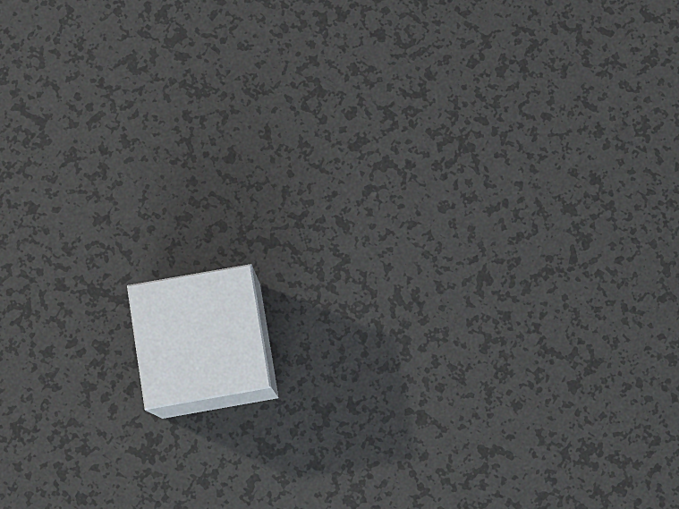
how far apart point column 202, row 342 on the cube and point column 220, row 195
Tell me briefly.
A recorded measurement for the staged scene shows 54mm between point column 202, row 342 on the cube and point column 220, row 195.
It comes to 54mm.
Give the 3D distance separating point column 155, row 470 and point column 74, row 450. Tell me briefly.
I get 22mm.
